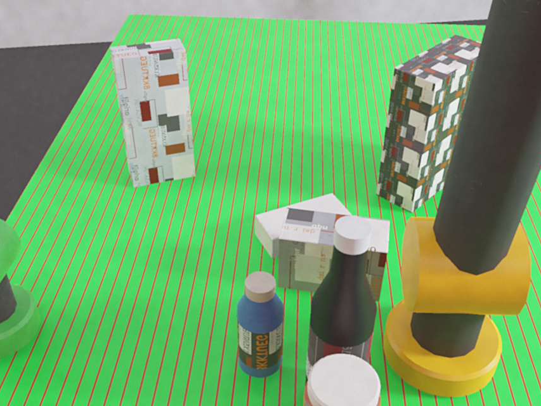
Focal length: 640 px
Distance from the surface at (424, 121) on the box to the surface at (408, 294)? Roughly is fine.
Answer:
27 centimeters
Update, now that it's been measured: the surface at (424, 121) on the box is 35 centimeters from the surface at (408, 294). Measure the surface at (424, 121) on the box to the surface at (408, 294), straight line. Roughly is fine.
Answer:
35 centimeters
